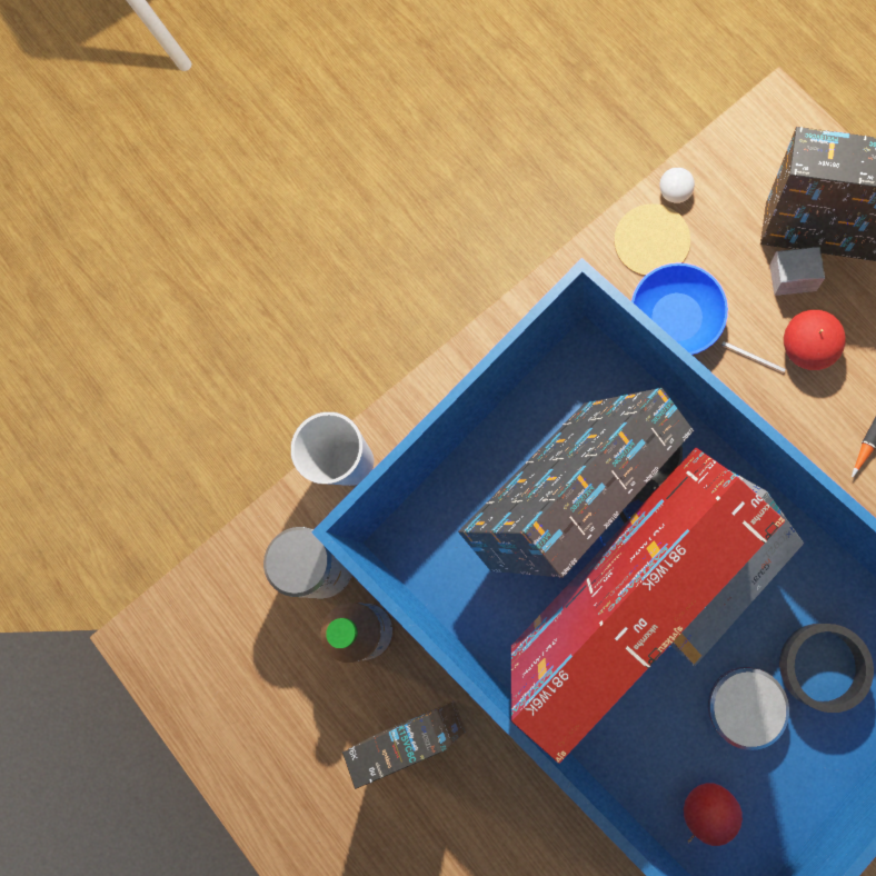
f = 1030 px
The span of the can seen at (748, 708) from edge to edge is 0.087 m.
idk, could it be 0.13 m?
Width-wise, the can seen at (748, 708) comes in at 0.087 m.
